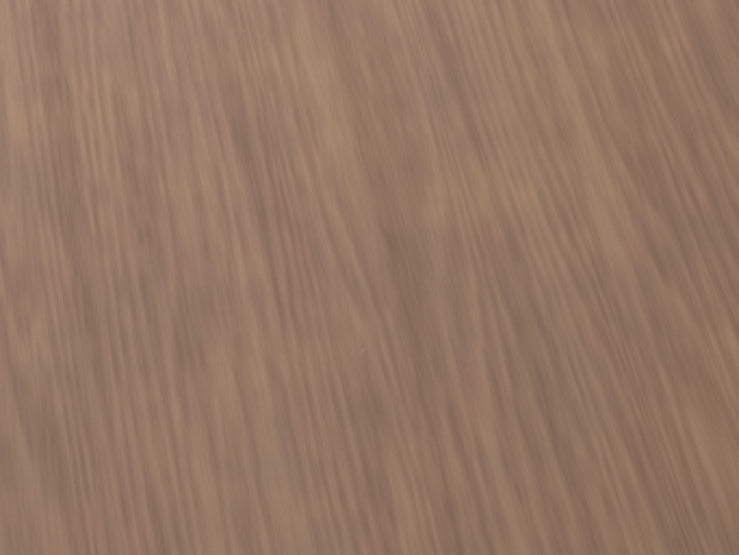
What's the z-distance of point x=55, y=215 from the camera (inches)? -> 20.4
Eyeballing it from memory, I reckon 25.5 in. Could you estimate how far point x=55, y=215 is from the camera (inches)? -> 20.4
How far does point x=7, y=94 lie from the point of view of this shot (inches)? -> 21.5
